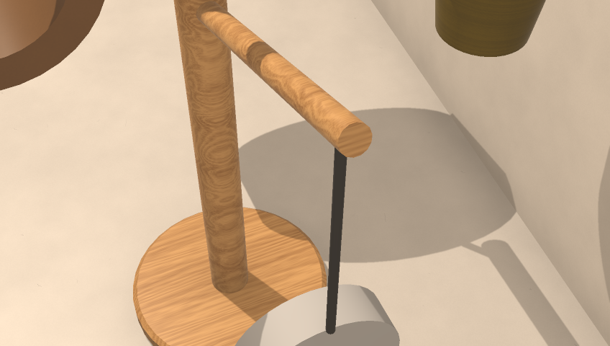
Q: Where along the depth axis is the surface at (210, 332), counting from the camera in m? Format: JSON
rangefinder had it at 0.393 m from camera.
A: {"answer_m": 0.393}
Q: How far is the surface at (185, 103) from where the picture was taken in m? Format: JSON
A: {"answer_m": 0.522}
